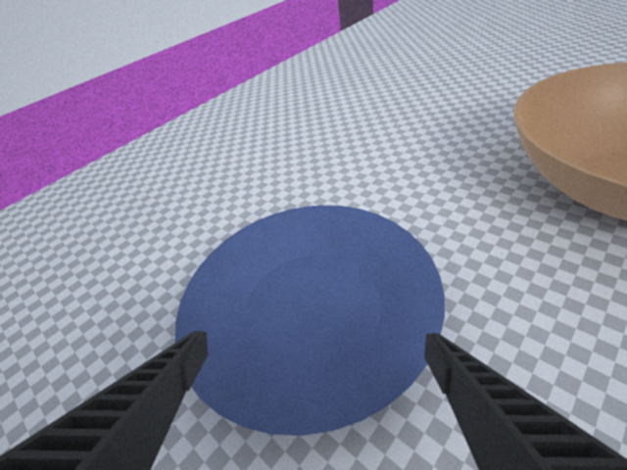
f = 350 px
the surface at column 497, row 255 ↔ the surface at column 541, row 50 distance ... 37 cm
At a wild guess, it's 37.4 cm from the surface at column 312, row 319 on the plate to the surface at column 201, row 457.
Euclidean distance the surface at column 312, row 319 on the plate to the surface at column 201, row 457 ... 8.6 cm
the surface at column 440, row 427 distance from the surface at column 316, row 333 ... 7.5 cm
